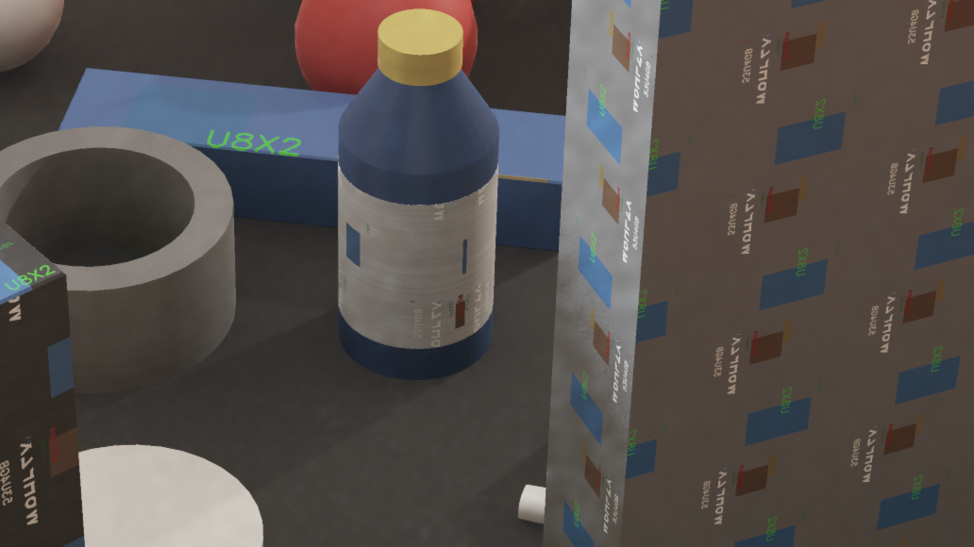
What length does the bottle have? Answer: Around 5.6 inches.
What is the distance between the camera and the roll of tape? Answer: Around 46.1 inches.
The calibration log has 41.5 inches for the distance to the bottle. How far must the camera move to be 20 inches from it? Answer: 21.5 inches.
